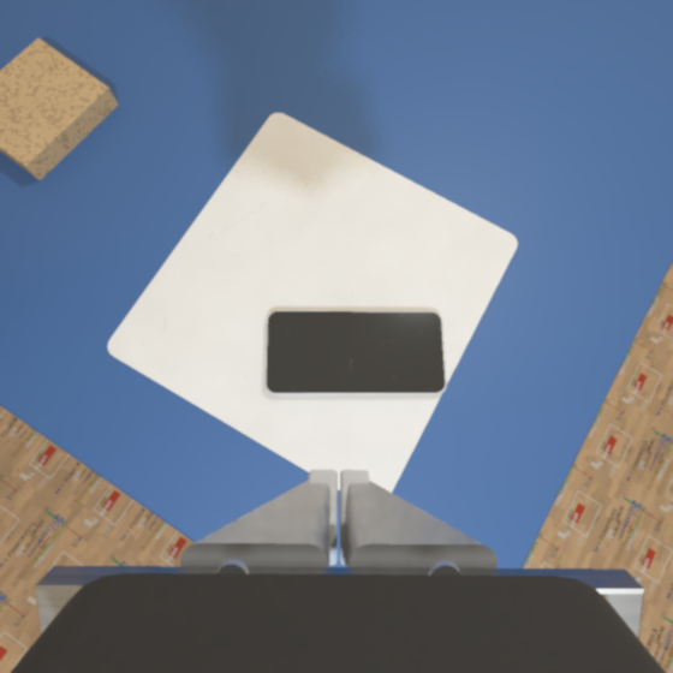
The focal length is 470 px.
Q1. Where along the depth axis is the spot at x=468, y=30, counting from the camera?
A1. 19.9 inches

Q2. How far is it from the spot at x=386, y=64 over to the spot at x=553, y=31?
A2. 7.5 inches

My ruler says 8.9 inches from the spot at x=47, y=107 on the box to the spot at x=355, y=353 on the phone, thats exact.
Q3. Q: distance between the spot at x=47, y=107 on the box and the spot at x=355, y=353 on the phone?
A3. 8.9 inches

